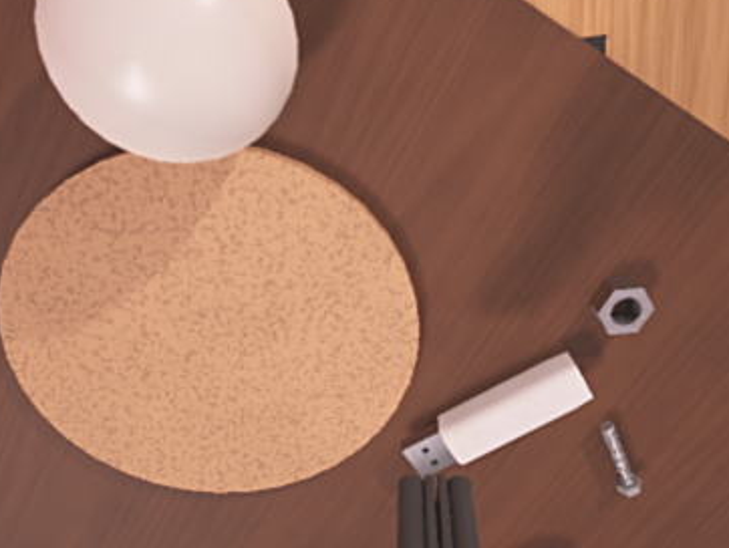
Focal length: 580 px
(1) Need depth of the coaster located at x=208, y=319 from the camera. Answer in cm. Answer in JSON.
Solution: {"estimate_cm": 14.2}
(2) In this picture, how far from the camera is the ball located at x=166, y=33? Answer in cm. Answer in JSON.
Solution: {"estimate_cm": 8.2}
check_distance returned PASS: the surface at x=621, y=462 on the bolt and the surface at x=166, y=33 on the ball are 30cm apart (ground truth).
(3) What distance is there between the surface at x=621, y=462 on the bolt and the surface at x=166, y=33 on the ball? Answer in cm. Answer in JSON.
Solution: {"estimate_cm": 30}
